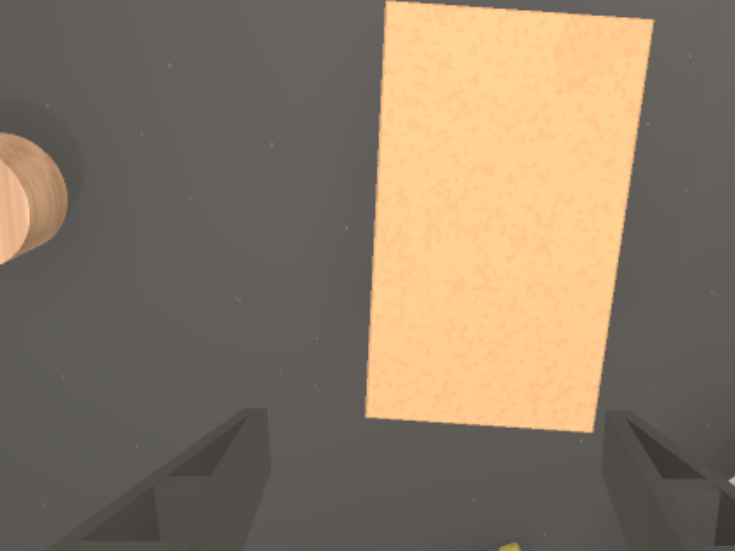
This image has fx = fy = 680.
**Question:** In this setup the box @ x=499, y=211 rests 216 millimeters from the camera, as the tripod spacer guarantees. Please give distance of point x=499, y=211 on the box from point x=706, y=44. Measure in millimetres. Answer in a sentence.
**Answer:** Taking depth into account, point x=499, y=211 on the box and point x=706, y=44 are 129 millimeters apart.

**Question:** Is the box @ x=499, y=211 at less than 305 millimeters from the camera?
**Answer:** Yes.

